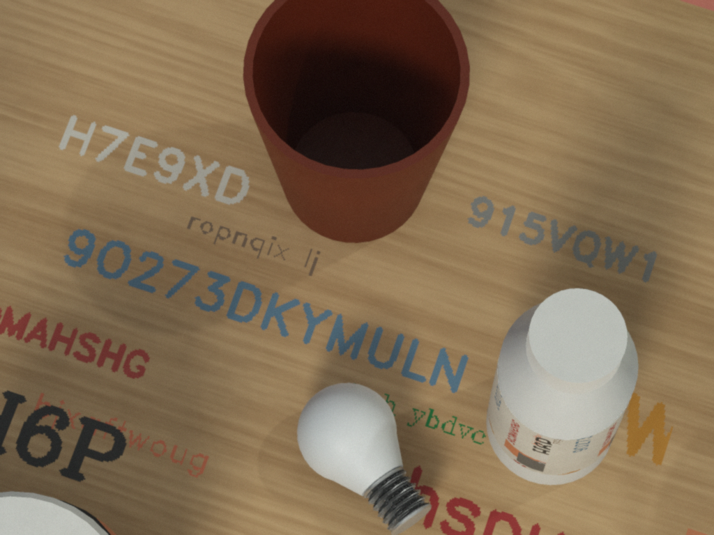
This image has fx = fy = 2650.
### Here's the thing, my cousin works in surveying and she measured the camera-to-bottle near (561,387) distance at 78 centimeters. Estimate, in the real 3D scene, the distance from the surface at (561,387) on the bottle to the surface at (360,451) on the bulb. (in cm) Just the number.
8.8

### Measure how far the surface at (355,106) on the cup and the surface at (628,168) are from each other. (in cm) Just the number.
9.5

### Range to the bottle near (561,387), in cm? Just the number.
78

